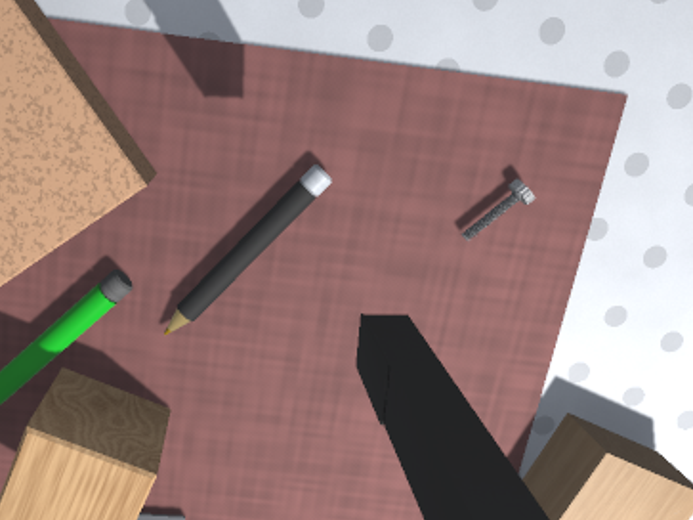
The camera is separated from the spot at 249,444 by 0.256 m.
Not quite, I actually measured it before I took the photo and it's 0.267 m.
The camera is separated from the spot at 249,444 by 0.267 m.
